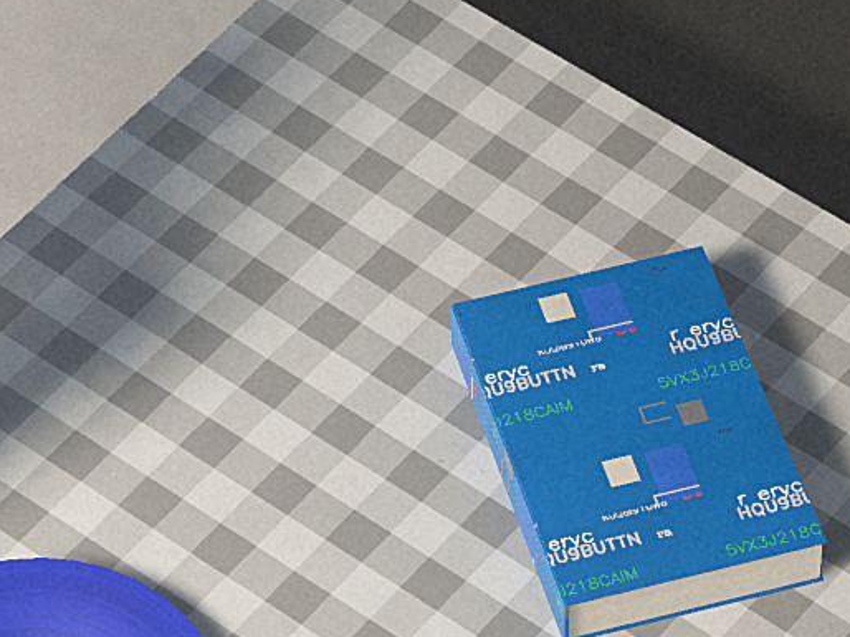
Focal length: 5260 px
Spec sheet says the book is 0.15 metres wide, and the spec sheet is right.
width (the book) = 0.15 metres
